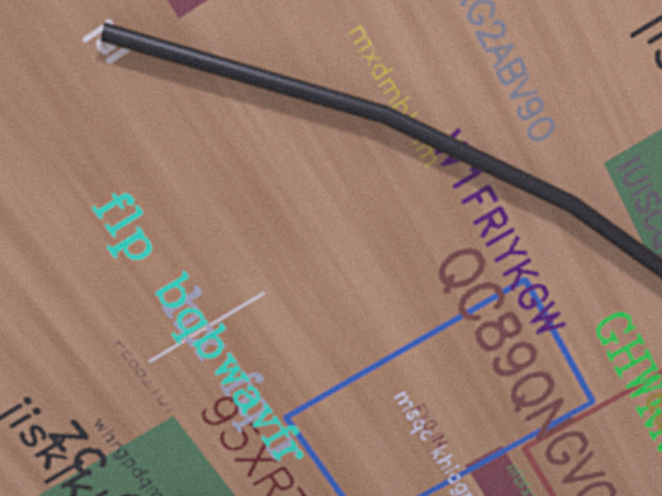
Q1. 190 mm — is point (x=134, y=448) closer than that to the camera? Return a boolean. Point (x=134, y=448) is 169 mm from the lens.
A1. true

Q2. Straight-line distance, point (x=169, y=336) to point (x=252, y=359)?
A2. 16 mm

